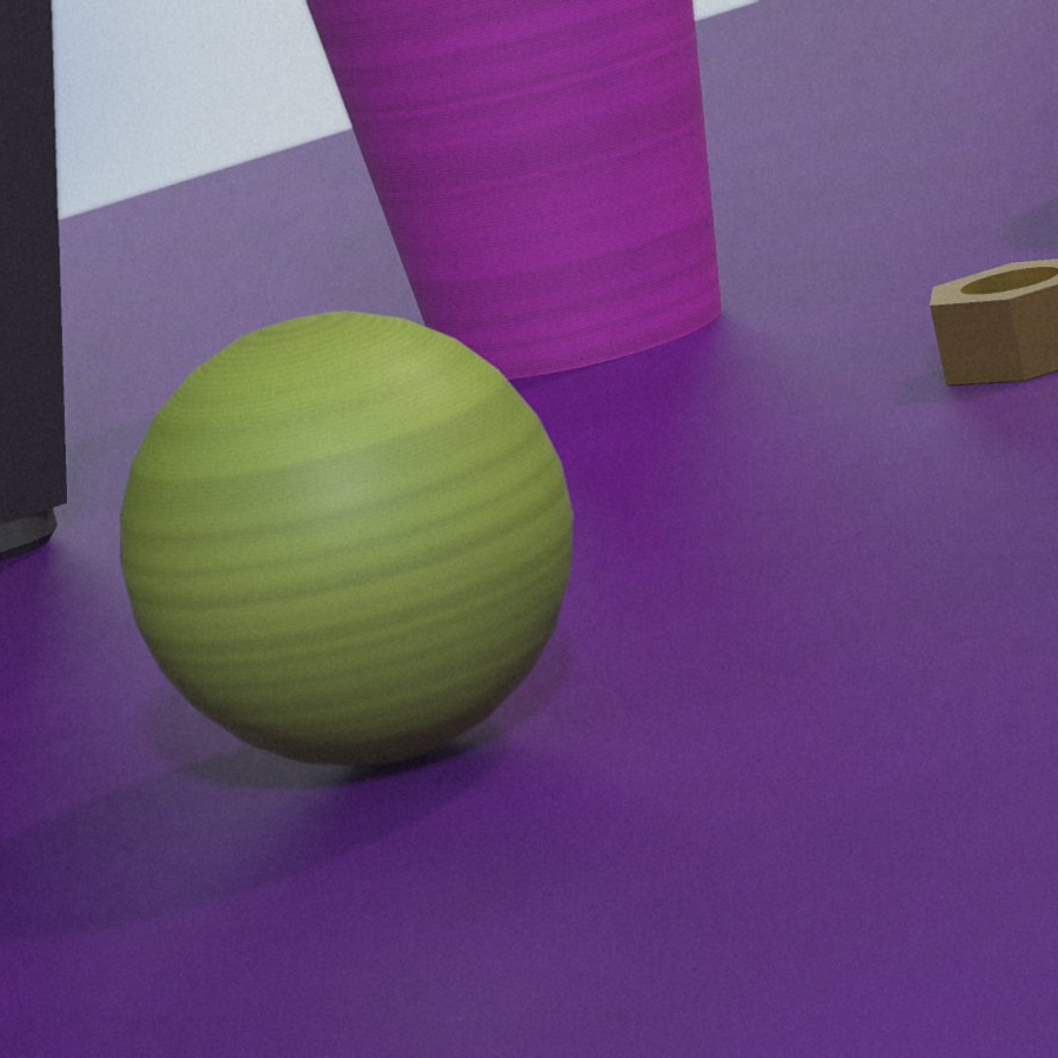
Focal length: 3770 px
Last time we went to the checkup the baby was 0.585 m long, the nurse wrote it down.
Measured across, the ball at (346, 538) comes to 0.055 m.
